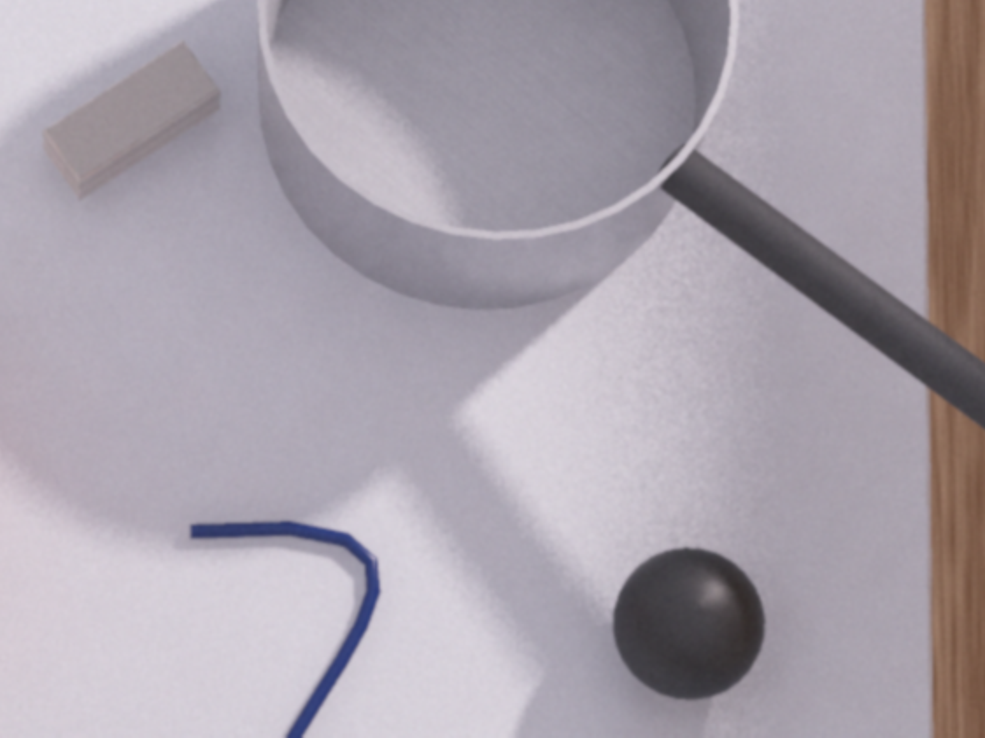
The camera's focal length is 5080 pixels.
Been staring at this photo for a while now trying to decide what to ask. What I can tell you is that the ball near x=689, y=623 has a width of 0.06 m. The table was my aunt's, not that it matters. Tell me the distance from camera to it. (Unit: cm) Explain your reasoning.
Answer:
Real span: about 6.0 cm (given)
Endpoints: (622, 586), (753, 659)
Apparent span = sqrt((753 - 622)^2 + (659 - 586)^2) = 150 px
Distance = focal length * real span / apparent span = 5080 * 6.0 / 150 = 203.2 cm
